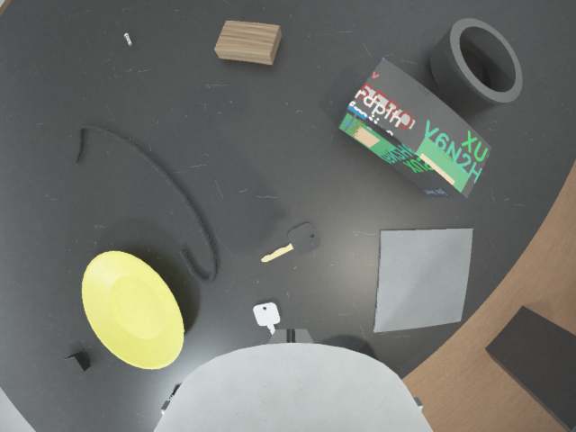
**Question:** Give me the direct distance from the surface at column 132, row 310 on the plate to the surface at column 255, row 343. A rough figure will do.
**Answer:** 15 centimetres

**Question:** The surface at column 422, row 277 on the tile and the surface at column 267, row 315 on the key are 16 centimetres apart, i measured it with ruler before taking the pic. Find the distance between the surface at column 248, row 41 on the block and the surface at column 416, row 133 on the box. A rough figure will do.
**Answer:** 17 centimetres

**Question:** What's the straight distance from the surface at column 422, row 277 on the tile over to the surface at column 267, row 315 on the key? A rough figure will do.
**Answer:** 16 centimetres

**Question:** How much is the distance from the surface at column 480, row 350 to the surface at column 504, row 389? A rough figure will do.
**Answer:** 58 centimetres

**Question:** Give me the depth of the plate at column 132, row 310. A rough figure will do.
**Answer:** 26 centimetres

